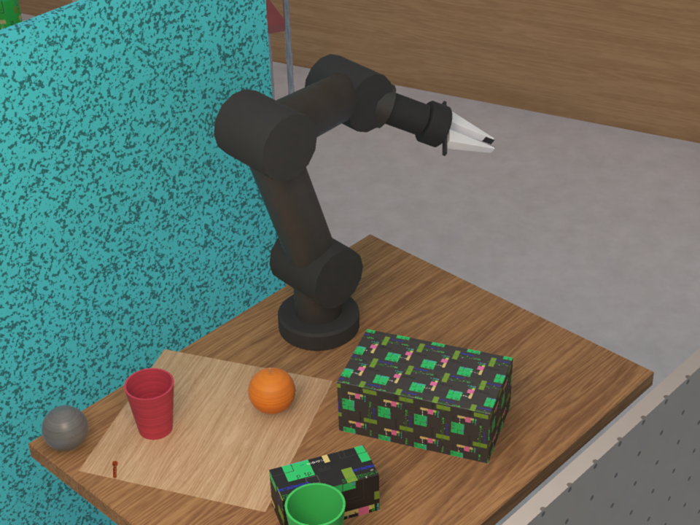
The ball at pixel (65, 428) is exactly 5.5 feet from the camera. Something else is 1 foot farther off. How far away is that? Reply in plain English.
Going by the figure you gave, it's 6.5 feet.
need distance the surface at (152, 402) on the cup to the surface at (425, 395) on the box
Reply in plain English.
I get 1.2 feet.
